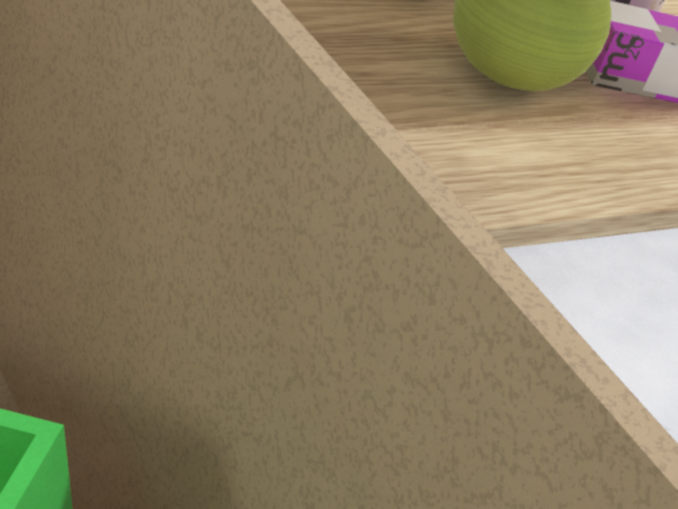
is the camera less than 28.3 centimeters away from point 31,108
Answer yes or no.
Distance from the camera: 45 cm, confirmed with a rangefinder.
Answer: No
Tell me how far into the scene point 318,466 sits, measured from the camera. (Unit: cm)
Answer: About 31.3 centimeters
